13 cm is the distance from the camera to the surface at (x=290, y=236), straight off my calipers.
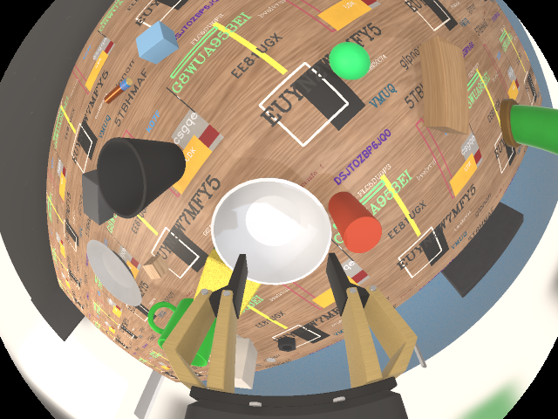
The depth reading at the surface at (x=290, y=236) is 13 cm.
